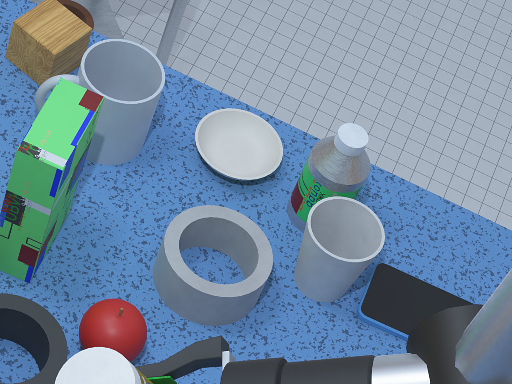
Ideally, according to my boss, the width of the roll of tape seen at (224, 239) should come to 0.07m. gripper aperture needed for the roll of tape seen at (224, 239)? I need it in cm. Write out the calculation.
Distance from the camera ≈ 161.1 cm
Endpoints: (162, 241), (262, 289)
Size in the image = √((262 - 162)² + (289 - 241)²) = 111 px
Focal length ≈ 1760 px
True size = distance from the camera · size in the image / focal length = 161.1 · 111 / 1760 = 10.2 cm
